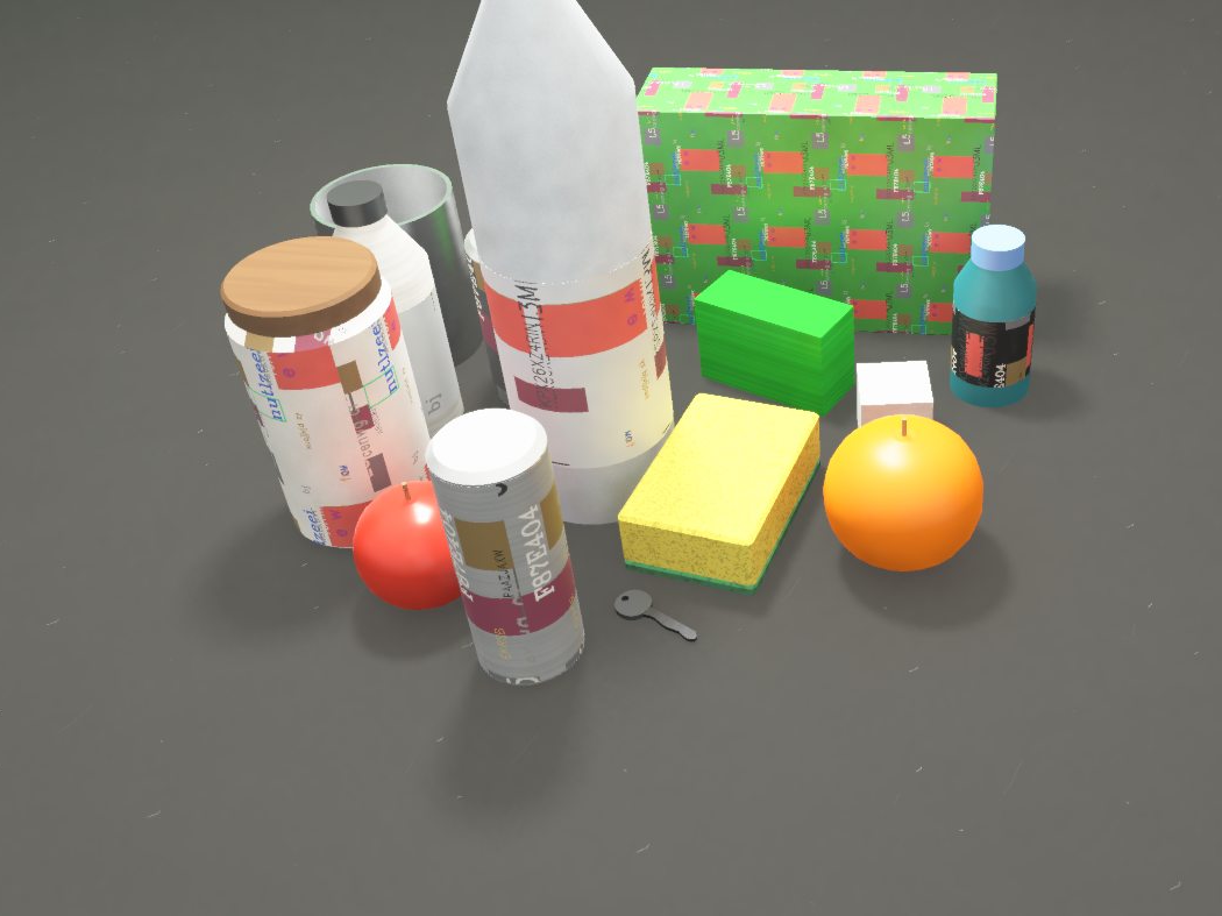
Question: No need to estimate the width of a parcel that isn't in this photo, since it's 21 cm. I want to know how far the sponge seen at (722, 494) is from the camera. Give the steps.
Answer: Physical span ≈ 8.1 cm
Endpoints: (655, 458), (790, 525)
Apparent span = √((790 − 655)² + (525 − 458)²) = 151 px
Focal length ≈ 1360 px
Depth = focal length × physical span ÷ apparent span = 1360 × 8.1 ÷ 151 = 73.0 cm
